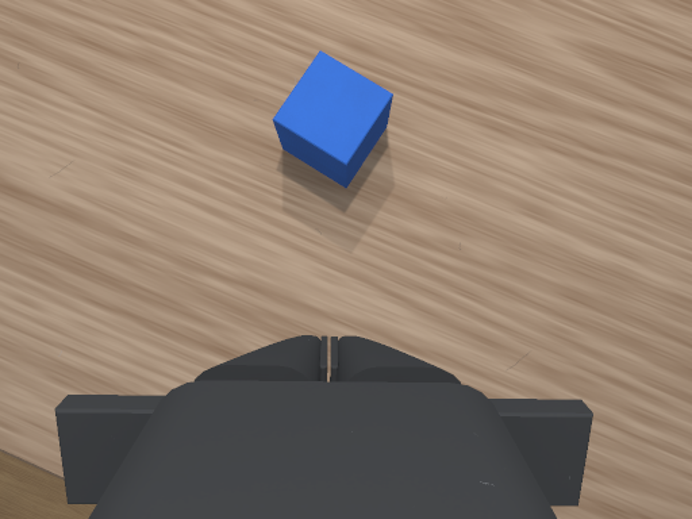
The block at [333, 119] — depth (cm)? ~24.4 centimeters.
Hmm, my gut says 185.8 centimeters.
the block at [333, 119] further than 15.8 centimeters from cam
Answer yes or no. Yes.
